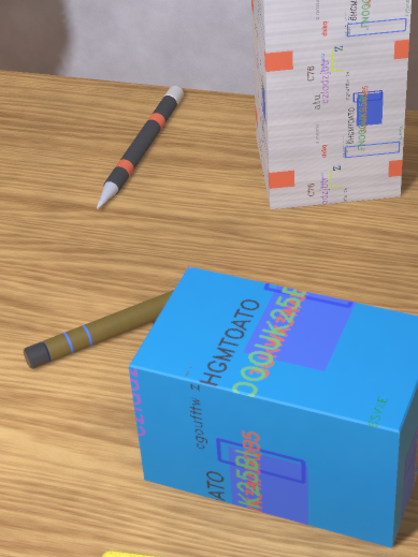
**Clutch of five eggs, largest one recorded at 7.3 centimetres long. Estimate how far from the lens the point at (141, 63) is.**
101.6 centimetres

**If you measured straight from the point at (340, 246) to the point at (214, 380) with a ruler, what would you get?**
20.1 centimetres

